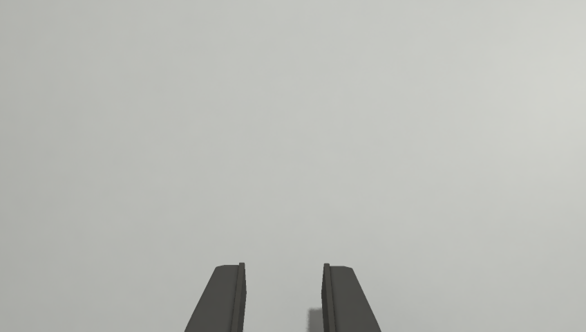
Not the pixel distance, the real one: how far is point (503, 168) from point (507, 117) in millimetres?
Around 13 mm
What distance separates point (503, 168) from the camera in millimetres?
Around 110 mm
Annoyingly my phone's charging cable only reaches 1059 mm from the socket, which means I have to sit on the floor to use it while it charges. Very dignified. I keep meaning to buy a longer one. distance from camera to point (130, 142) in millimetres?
Around 150 mm
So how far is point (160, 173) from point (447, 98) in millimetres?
Around 91 mm
